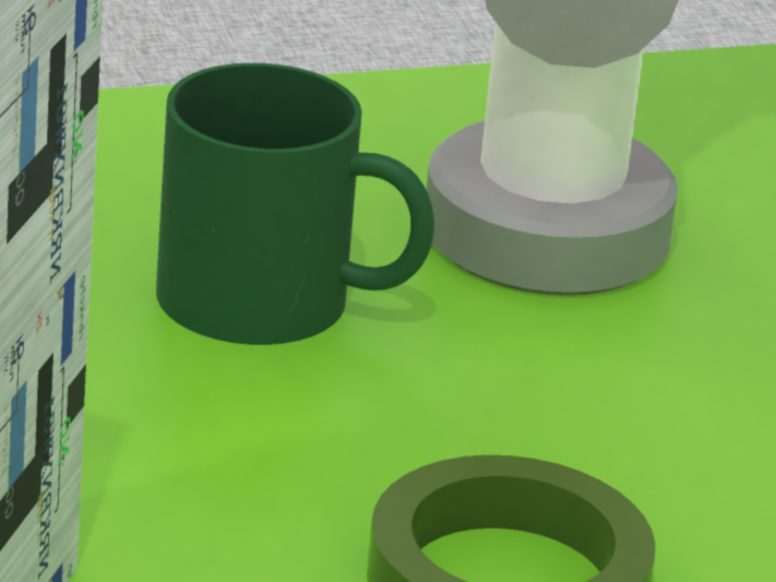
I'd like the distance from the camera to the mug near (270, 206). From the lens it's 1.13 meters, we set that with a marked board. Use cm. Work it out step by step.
Distance = 113.0 cm (given)
There's nothing to calculate: the depth is 113.0 cm.
